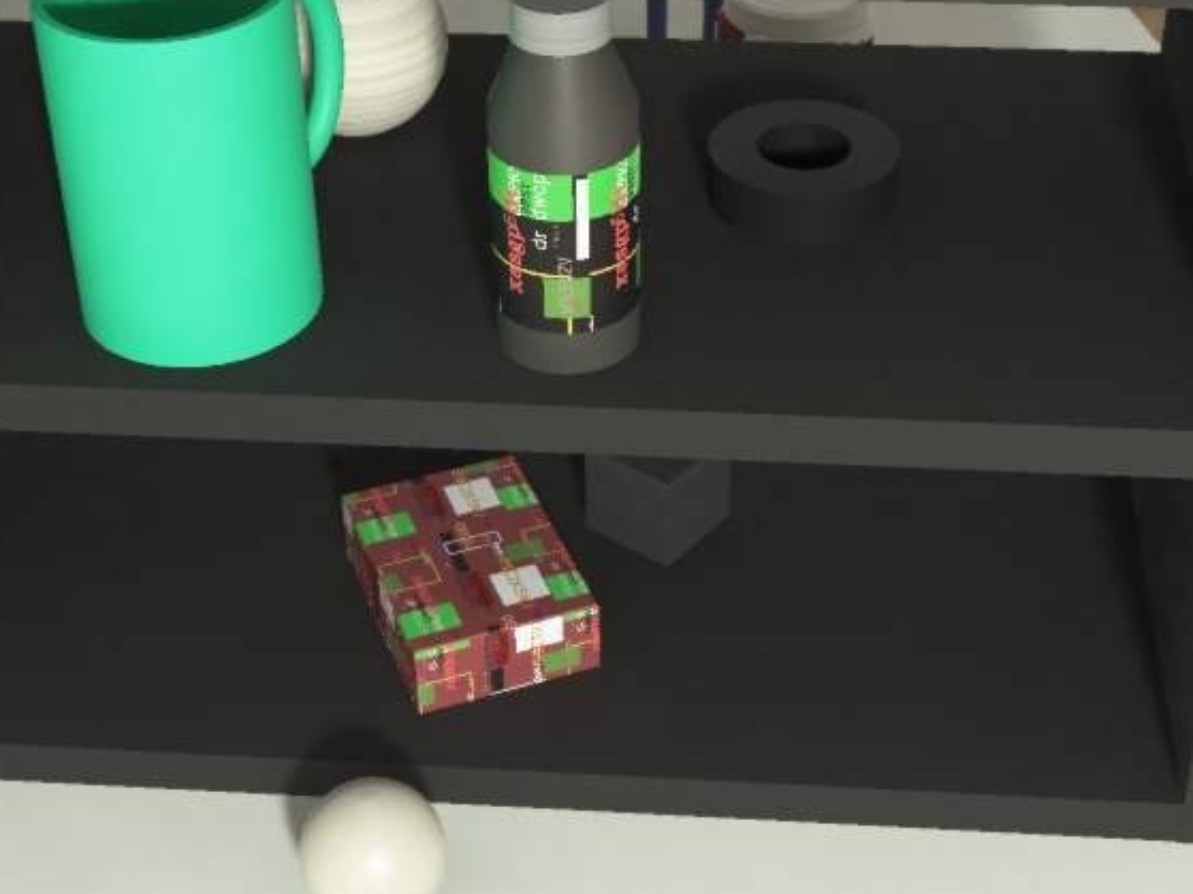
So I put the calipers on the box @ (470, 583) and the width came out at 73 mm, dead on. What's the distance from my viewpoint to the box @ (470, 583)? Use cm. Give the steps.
Physical size: about 7.3 cm (given)
Endpoints: (371, 607), (569, 554)
Size in pixels = sqrt((569 - 371)^2 + (607 - 554)^2) = 205 px
Focal length: about 2320 px
Depth = focal length * physical size / size in pixels = 2320 * 7.3 / 205 = 82.6 cm
